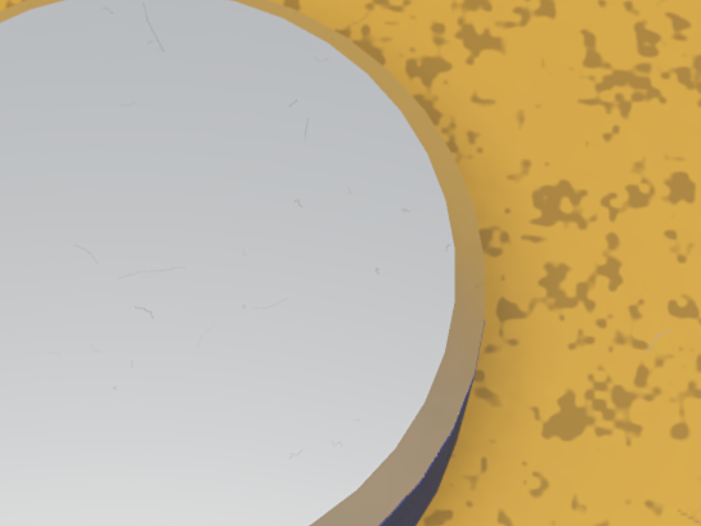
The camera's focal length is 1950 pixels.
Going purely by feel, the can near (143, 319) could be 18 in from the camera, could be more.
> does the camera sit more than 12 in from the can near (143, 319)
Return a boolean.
False
